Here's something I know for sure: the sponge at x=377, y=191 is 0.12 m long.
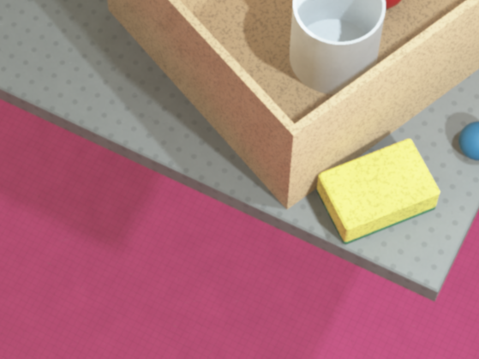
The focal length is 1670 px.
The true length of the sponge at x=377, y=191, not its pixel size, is 0.12 m.
